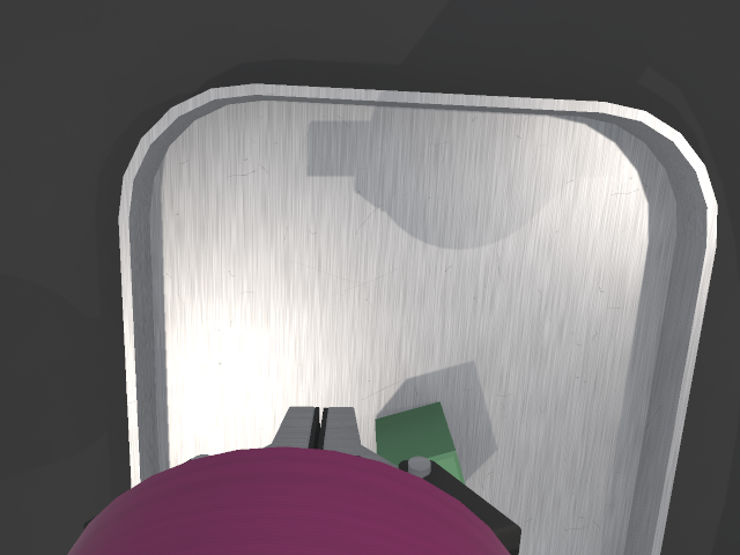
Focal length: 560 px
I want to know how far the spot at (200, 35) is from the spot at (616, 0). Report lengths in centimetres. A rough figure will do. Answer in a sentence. The Euclidean distance from the spot at (200, 35) to the spot at (616, 0) measures 17 centimetres.
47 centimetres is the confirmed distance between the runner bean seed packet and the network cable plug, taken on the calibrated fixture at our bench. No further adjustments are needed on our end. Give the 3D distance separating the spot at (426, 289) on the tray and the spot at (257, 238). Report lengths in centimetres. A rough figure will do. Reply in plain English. Straight-line distance, the spot at (426, 289) on the tray to the spot at (257, 238): 8 centimetres.
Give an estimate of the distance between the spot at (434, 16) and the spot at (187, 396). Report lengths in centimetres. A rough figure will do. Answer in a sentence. The segment joining the spot at (434, 16) and the spot at (187, 396) has a length of 20 centimetres.
